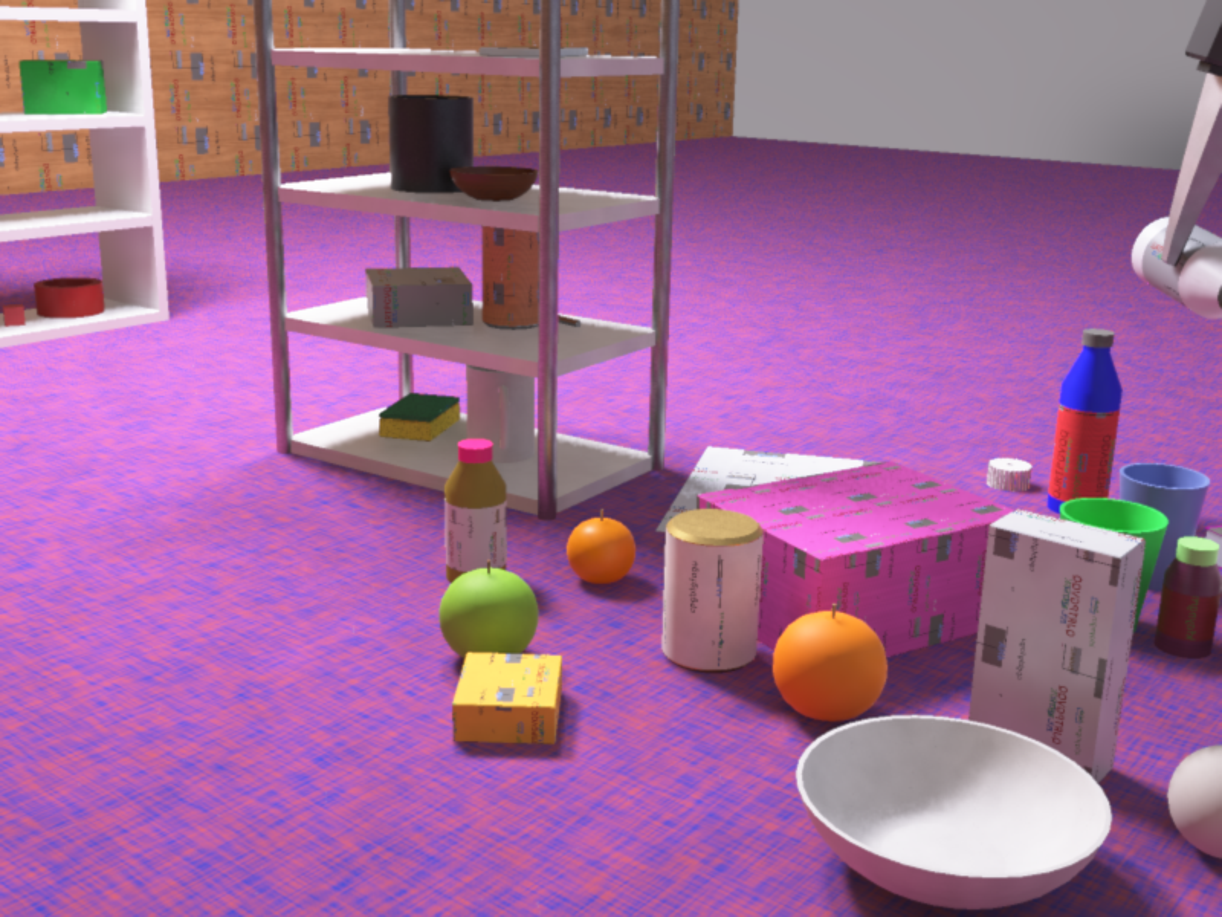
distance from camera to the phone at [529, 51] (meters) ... 1.322
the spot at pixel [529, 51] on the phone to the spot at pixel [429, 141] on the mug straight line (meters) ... 0.174
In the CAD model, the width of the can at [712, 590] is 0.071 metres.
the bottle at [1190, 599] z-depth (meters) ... 1.097
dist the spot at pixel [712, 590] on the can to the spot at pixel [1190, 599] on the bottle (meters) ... 0.386
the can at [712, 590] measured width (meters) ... 0.071
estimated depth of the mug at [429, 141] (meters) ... 1.453
